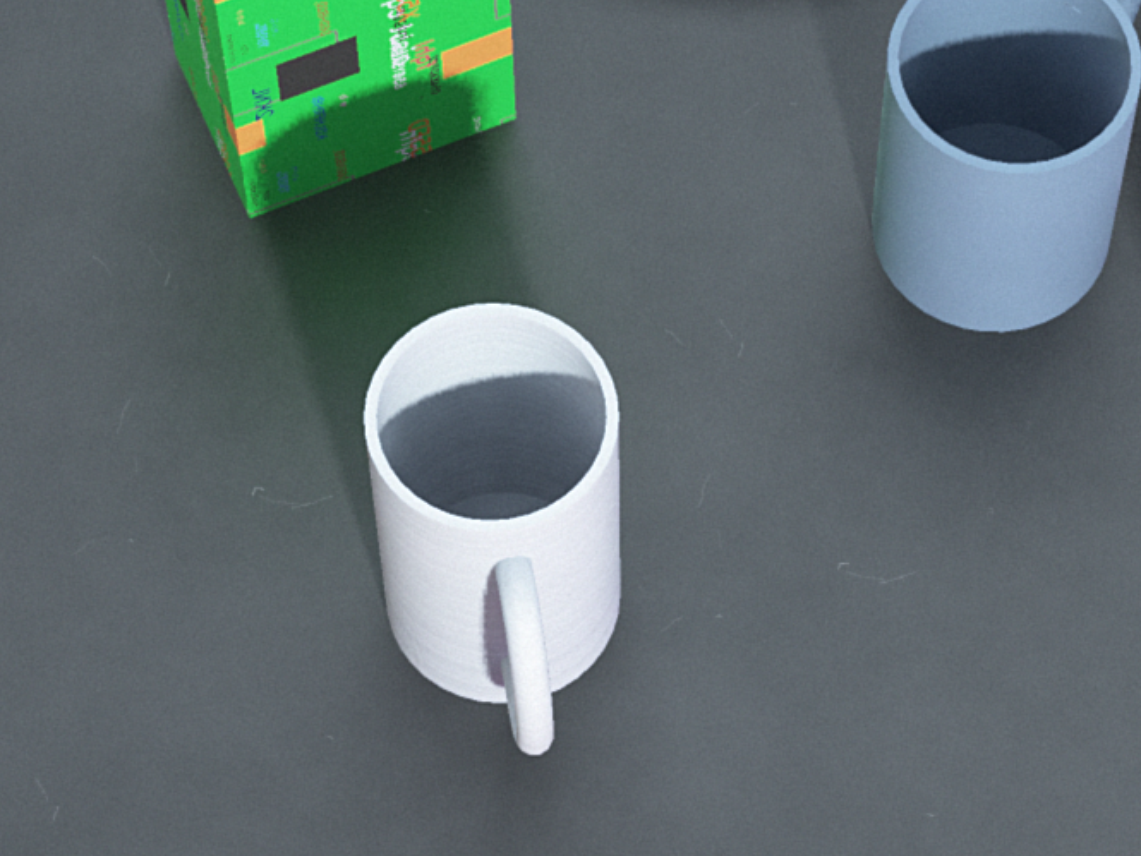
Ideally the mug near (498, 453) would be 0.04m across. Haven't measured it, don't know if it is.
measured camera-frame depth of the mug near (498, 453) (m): 1.28
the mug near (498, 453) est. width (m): 0.06
